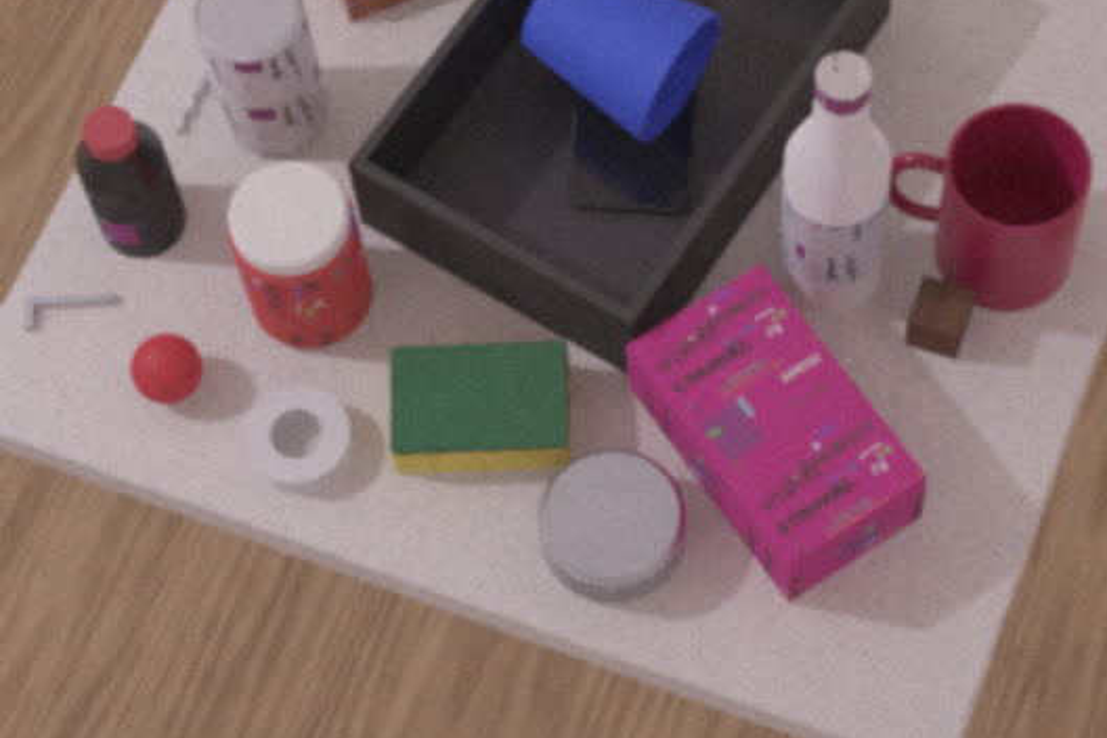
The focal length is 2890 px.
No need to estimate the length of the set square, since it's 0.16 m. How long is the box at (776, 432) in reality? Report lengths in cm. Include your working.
Distance from the camera ≈ 166.2 cm
Edges: (687, 308), (867, 553)
Size in the image = √((867 - 687)² + (553 - 308)²) = 304 px
Actual size = distance from the camera · size in the image / focal length = 166.2 · 304 / 2890 = 17.5 cm
